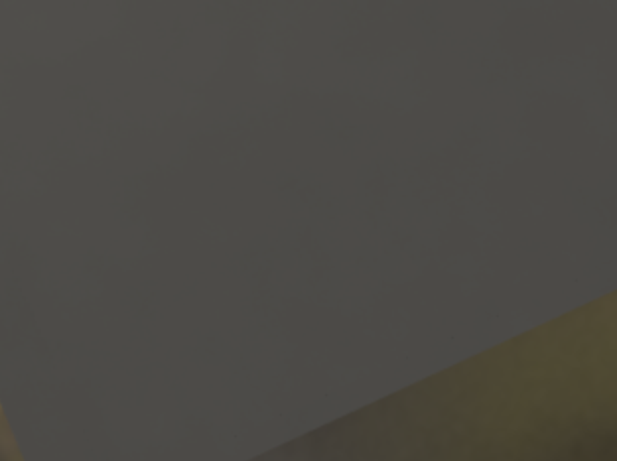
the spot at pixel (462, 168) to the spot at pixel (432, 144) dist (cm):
0.6
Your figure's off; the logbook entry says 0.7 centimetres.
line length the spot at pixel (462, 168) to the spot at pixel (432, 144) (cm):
0.7
